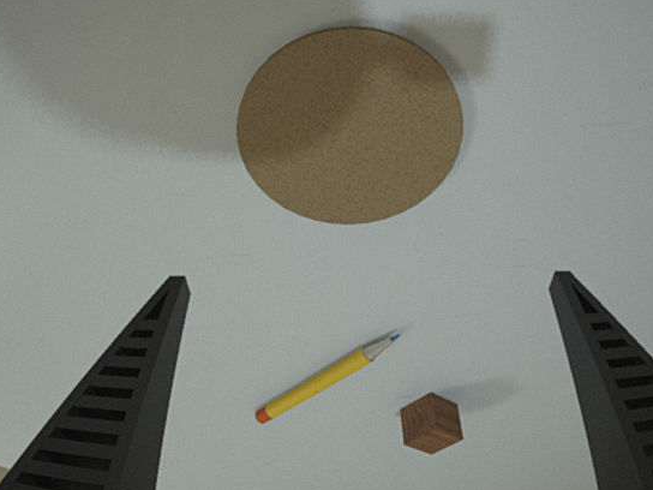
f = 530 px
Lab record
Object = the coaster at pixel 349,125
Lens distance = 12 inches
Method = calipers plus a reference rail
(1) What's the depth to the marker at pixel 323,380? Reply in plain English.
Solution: That's 18.7 inches.
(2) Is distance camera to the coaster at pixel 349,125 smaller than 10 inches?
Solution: nope
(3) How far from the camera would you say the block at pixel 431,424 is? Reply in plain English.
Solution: That's 19.3 inches.
